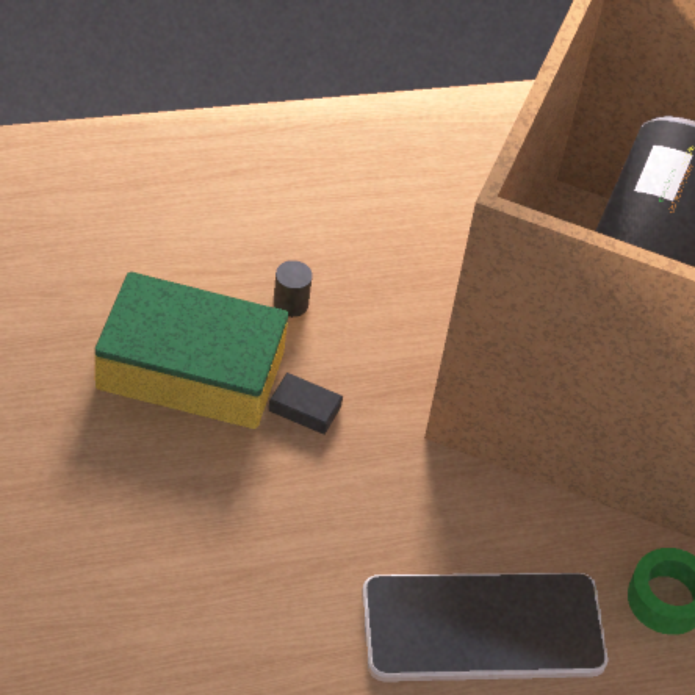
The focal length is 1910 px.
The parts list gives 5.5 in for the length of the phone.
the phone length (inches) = 5.5
